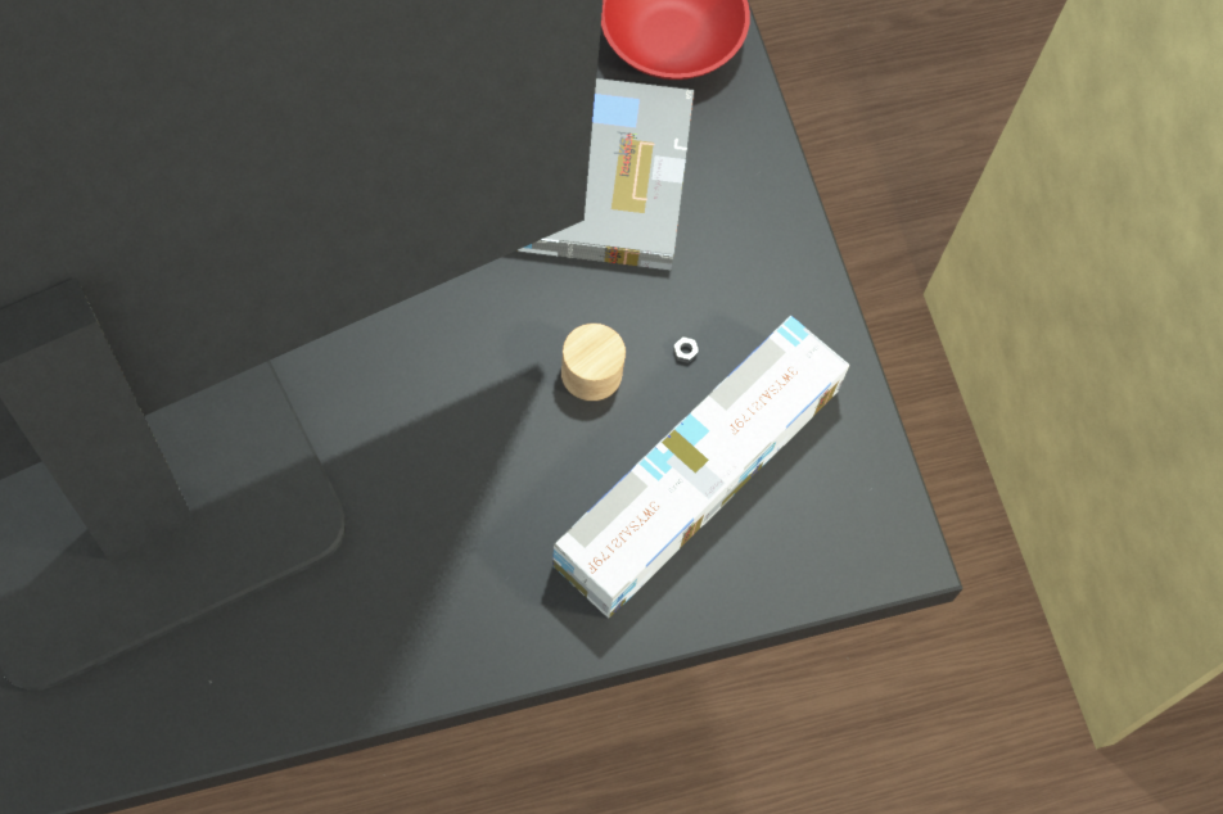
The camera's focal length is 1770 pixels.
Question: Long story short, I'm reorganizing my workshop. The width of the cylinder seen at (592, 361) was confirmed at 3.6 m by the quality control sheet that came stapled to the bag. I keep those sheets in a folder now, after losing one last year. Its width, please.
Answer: That 3.6 m doesn't fit this picture. I'd estimate 3.6 centimeters.

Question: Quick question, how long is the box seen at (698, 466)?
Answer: 20.9 centimeters

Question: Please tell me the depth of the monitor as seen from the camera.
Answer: 78 centimeters

